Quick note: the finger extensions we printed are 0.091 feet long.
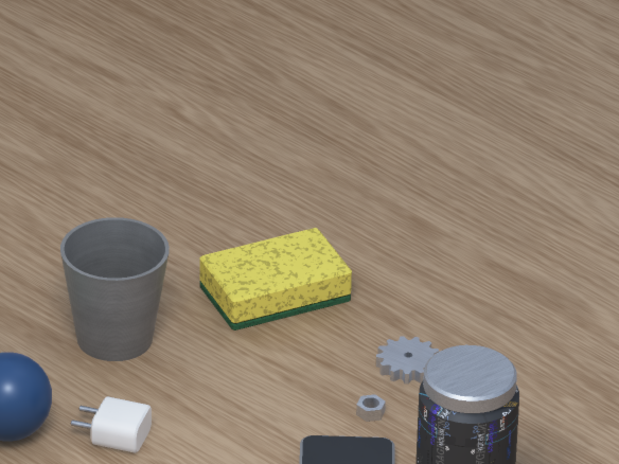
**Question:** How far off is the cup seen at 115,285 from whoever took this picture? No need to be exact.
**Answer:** Around 13 feet

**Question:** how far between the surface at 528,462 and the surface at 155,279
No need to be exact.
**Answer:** Around 1 foot

